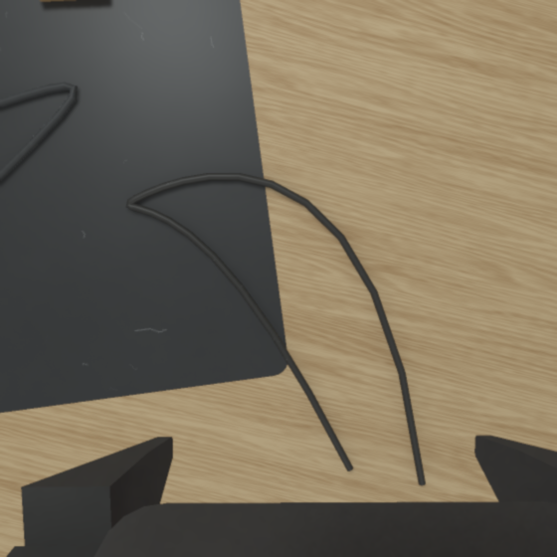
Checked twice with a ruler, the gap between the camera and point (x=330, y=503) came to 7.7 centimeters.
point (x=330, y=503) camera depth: 7.7 centimeters
